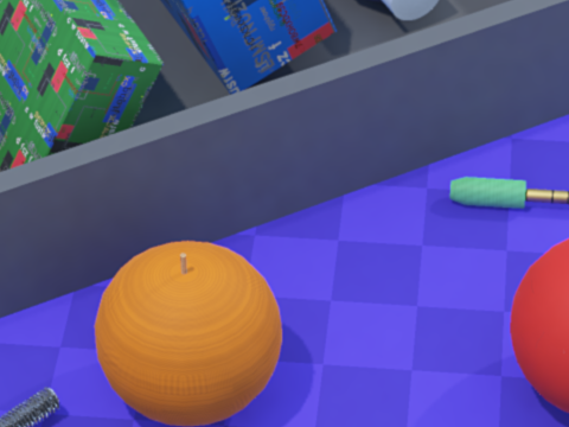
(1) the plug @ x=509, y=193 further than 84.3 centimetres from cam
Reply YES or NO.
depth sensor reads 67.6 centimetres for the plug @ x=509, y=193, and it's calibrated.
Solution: NO
